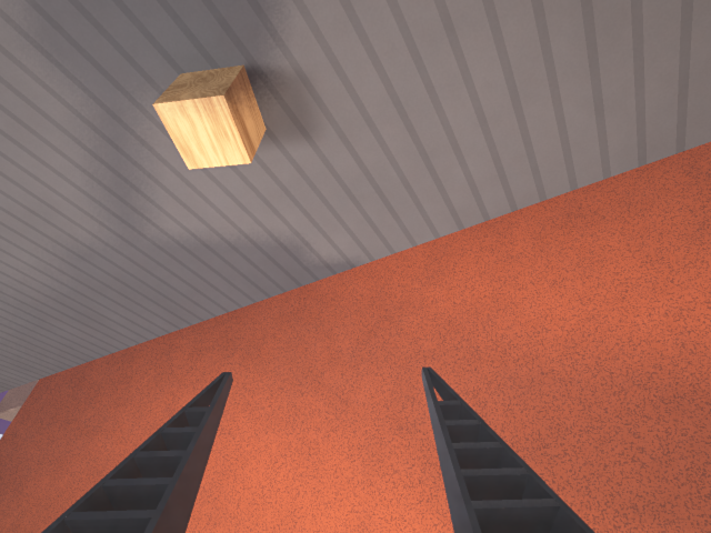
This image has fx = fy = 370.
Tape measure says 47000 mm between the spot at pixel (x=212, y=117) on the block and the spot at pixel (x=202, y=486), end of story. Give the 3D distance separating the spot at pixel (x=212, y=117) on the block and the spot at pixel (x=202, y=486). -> 47000 mm can't be right. It looks like about 623 mm.
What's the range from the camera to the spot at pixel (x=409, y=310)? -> 571 mm
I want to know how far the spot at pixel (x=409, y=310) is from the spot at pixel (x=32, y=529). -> 892 mm
